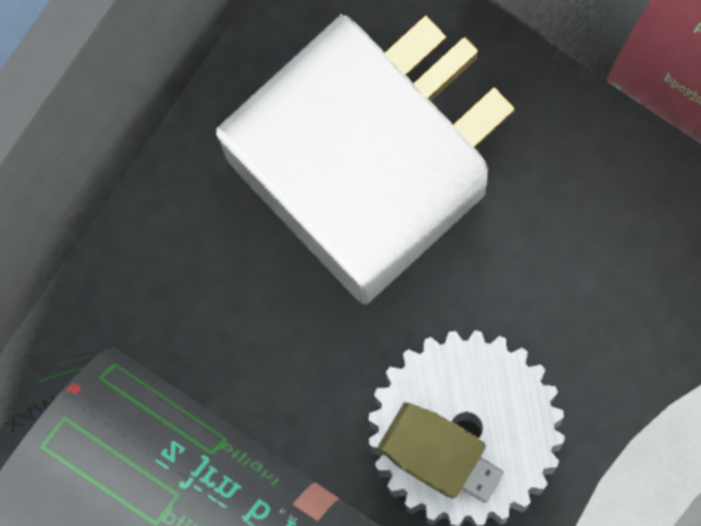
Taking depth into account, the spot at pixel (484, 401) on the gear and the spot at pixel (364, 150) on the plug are 6.1cm apart.
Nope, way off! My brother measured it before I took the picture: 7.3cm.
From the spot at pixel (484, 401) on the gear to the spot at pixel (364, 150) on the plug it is 7.3cm.
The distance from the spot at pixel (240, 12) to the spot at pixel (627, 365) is 14cm.
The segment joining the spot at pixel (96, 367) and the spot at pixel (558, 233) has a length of 13.9cm.
